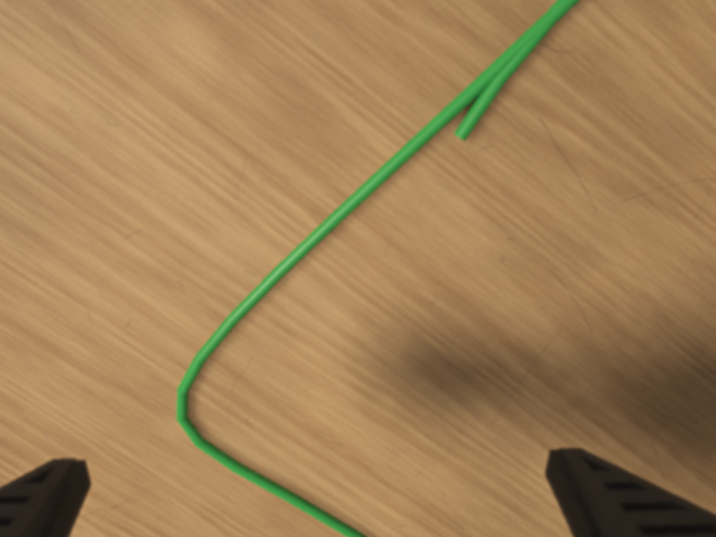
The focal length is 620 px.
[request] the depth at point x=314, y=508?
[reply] Point x=314, y=508 sits about 206 millimeters away.
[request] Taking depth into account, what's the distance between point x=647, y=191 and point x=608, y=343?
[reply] I'd say 45 millimeters.
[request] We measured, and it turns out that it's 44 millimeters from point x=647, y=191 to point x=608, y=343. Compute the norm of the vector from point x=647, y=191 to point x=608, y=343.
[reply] I get 44 millimeters.
